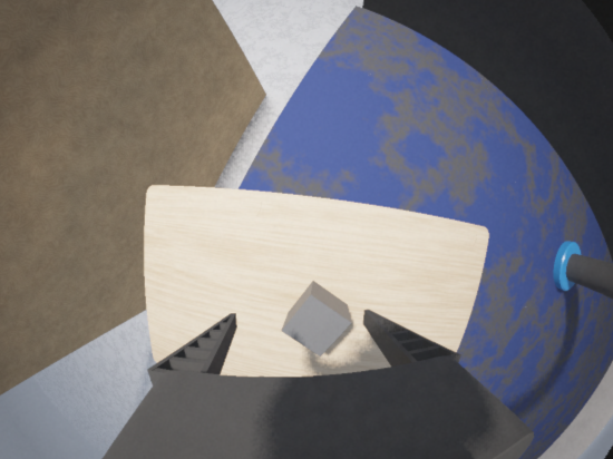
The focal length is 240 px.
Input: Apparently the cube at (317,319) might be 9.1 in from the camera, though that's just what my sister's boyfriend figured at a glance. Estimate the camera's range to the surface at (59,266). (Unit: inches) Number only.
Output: 12.7
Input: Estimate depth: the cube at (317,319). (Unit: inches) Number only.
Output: 9.4
